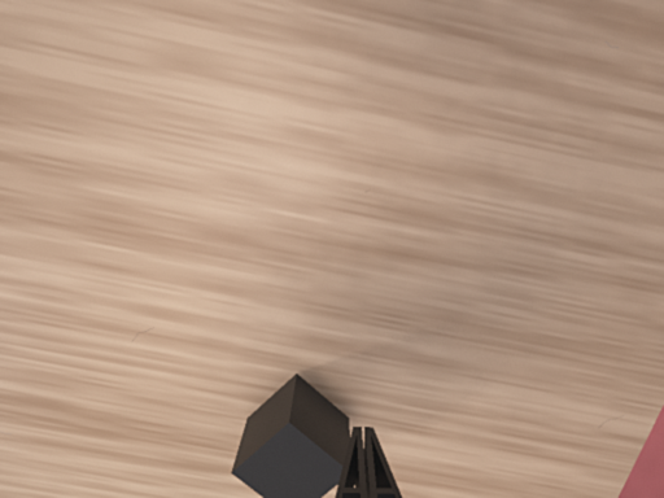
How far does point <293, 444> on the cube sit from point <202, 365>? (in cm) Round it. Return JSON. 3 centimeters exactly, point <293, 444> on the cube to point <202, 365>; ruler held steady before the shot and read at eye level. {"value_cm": 3}
